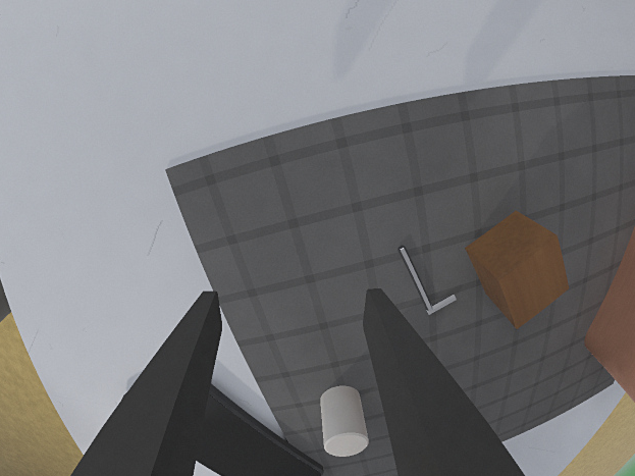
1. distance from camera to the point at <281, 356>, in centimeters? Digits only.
18
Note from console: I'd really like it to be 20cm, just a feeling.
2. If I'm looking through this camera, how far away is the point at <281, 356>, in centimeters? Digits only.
18
